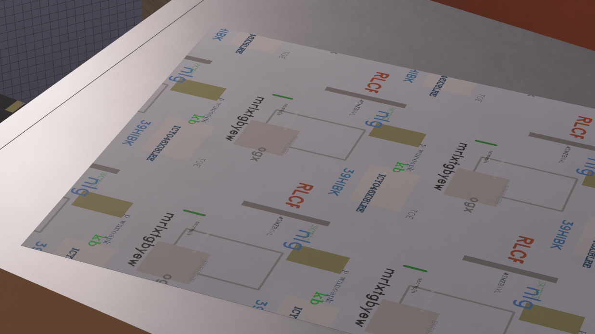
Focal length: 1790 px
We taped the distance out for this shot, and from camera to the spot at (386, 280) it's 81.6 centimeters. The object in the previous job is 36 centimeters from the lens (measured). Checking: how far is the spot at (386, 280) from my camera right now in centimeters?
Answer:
81.6 centimeters
